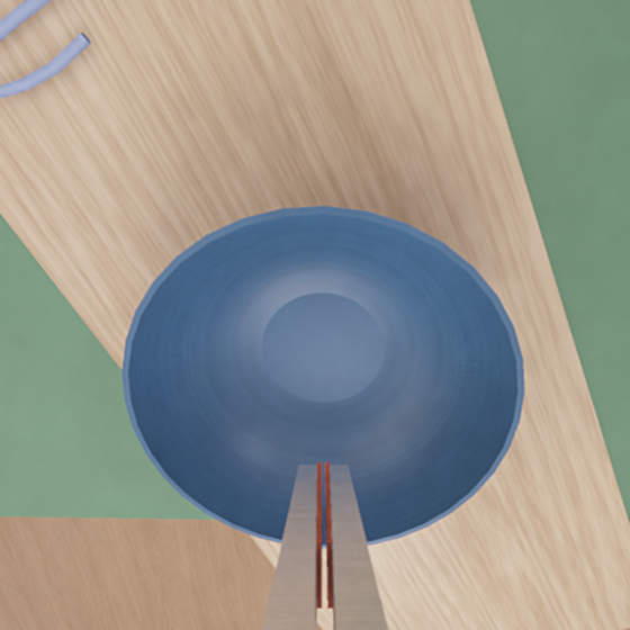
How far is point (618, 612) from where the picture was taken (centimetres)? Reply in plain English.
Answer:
Close to 32.1 centimeters.
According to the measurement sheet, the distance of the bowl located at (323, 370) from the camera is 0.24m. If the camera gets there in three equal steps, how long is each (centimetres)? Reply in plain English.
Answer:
Going by the figure you gave, it's 8 centimeters.
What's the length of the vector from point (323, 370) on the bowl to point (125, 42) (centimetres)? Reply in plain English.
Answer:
It comes to 19.7 centimeters.
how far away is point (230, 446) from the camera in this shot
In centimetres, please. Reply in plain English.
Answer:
The depth is 23.4 centimeters.
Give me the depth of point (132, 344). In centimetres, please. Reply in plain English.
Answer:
17.3 centimeters from the camera.
